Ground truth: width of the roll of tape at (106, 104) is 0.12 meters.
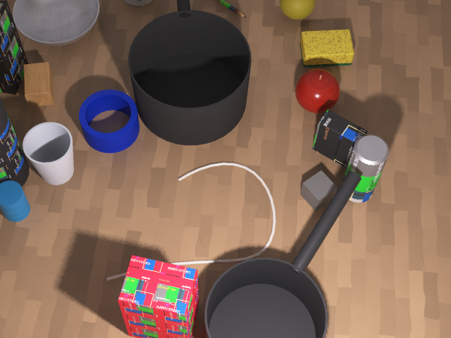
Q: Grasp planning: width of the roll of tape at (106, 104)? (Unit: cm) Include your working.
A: True size ≈ 12.0 cm, as given
So the width is 12.0 cm.
